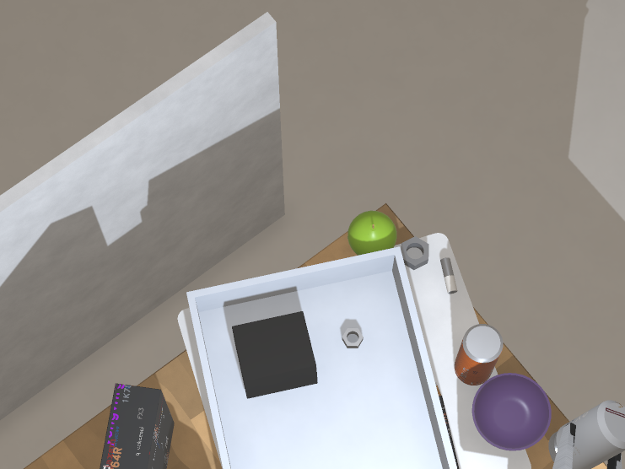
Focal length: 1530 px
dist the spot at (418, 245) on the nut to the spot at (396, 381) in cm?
20 centimeters
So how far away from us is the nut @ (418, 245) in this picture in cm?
217 centimeters
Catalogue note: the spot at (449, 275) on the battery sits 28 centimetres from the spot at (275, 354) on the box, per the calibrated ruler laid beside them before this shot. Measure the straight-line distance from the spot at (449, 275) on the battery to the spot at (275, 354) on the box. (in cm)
28 centimeters
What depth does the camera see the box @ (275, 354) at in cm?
205 centimeters
